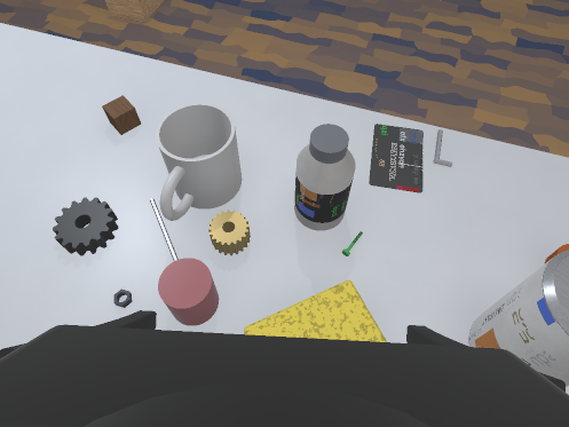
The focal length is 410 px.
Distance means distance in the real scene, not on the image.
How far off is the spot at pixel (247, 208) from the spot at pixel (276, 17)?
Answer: 61.6 in.
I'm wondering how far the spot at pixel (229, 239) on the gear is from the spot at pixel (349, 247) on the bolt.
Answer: 4.3 in.
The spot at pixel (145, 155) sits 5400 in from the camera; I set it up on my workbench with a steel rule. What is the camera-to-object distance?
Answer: Roughly 17.3 in. The 5400 in figure must have the wrong number or unit.
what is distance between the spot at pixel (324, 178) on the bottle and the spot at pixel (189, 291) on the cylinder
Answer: 5.4 in.
